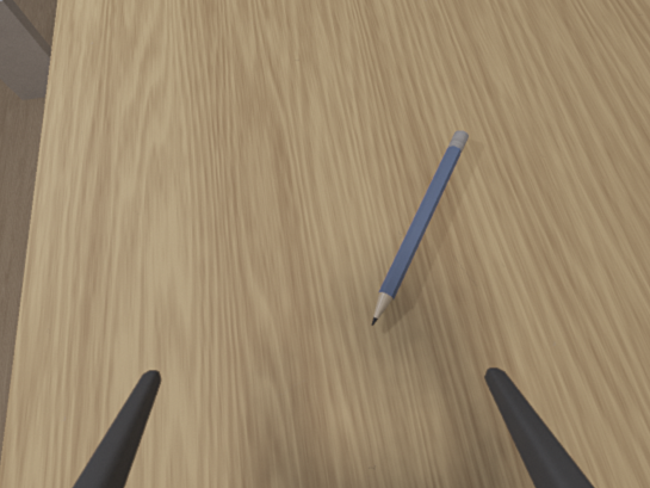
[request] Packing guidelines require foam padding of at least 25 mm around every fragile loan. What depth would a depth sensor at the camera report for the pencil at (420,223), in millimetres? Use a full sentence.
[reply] Along the camera's viewing axis, the pencil at (420,223) is 222 mm out.
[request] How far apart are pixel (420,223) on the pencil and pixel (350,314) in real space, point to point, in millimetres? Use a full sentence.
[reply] The 3D distance between pixel (420,223) on the pencil and pixel (350,314) comes to 67 mm.
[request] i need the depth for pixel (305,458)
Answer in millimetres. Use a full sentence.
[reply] Pixel (305,458) is at a depth of 188 mm.
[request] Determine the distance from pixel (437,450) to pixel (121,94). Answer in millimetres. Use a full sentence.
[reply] A straight line from pixel (437,450) to pixel (121,94) would be 299 mm long.
